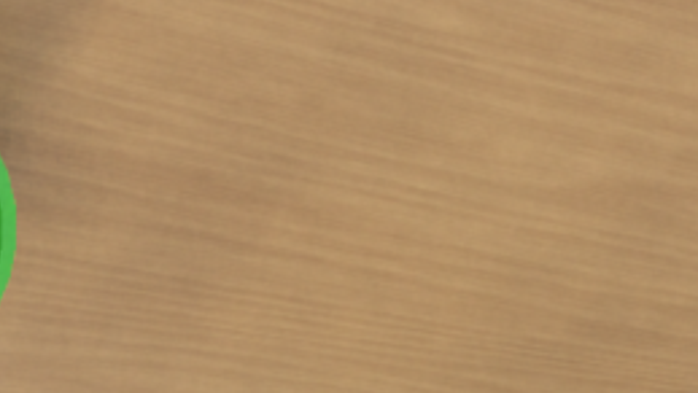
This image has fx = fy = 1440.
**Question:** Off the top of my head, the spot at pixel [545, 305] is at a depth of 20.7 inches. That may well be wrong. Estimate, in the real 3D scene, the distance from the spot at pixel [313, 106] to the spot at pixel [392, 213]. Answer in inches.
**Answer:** 1.6 inches

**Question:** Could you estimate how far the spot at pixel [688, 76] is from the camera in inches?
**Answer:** 14.1 inches

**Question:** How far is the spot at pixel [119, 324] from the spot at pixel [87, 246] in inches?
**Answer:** 1 inch

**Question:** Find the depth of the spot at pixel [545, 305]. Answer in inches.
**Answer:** 15.3 inches

